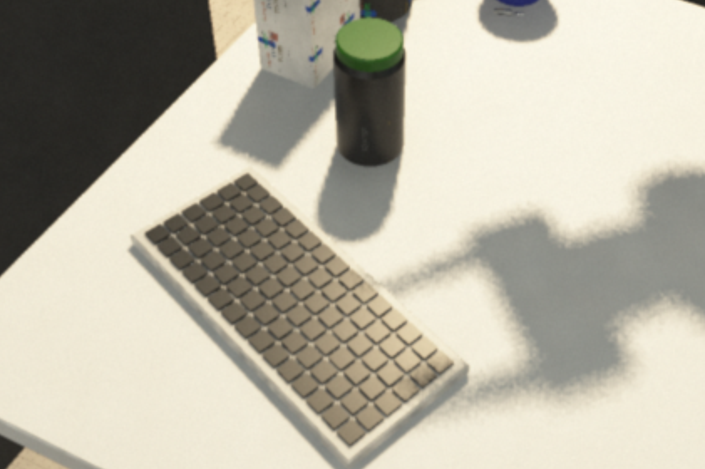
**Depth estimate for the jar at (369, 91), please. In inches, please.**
~38.5 inches

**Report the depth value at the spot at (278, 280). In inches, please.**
~37.8 inches

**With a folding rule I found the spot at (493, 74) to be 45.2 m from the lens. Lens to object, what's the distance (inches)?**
It looks closer to 45.2 inches, so I'd double-check that 45.2 m.

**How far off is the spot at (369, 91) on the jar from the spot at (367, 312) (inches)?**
~7.9 inches

